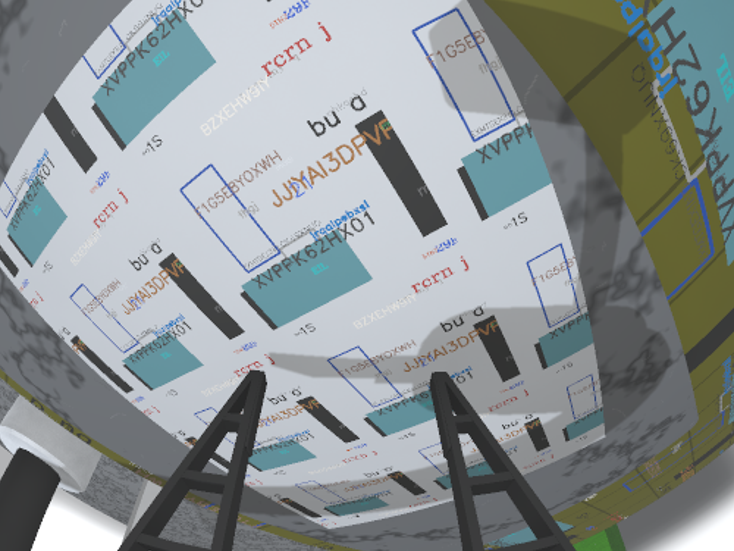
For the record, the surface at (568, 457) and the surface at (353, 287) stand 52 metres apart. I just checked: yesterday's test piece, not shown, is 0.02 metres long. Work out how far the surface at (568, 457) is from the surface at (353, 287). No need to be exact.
It looks closer to 0.19 metres, so I'd double-check that 52 metres.
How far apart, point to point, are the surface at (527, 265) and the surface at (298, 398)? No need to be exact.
around 0.11 metres
